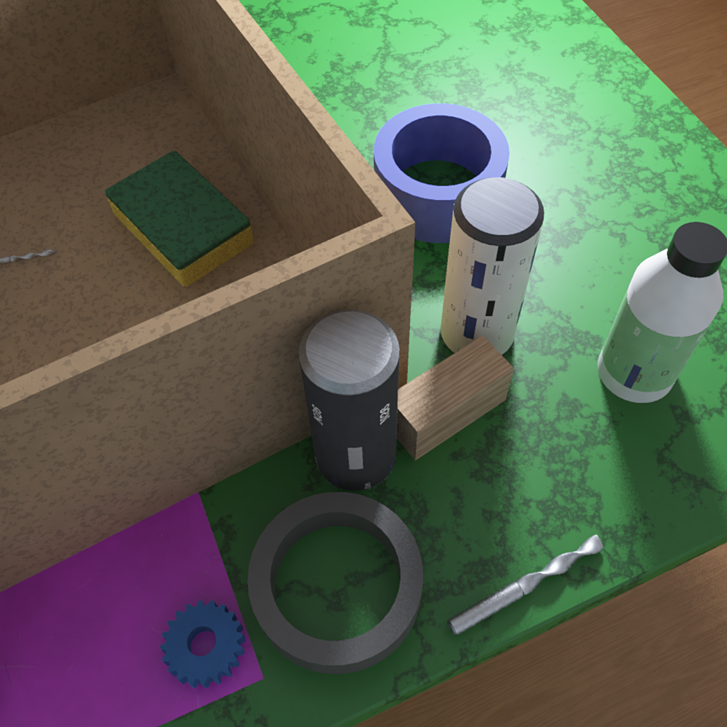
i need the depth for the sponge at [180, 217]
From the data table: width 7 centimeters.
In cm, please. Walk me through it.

Physical span = 7.0 cm (as stated)
Edge pixels: (147, 247), (212, 185)
Span in pixels = √((212 − 147)² + (247 − 185)²) = 90 px
Focal length ≈ 810 px
Depth = focal length × physical span / span in pixels = 810 × 7.0 / 90 = 63.0 cm
